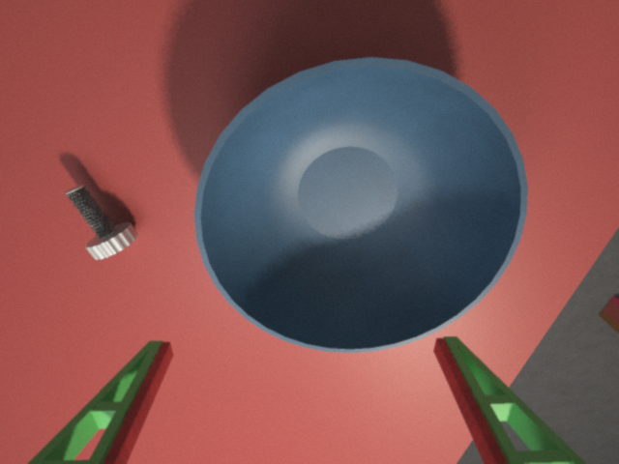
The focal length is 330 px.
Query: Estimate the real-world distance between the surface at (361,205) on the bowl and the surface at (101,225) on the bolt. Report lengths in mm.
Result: About 159 millimeters.
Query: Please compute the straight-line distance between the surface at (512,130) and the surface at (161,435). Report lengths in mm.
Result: That's roughly 405 millimeters.
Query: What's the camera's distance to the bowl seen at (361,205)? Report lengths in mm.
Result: That's 211 millimeters.
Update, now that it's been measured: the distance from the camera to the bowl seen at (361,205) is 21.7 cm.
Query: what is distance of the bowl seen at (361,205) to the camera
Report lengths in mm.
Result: It's 217 millimeters.
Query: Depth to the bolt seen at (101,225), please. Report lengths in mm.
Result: 208 millimeters from the camera.
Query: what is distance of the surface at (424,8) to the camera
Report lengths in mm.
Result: That's 169 millimeters.
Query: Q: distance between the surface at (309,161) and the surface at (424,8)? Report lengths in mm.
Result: It comes to 97 millimeters.
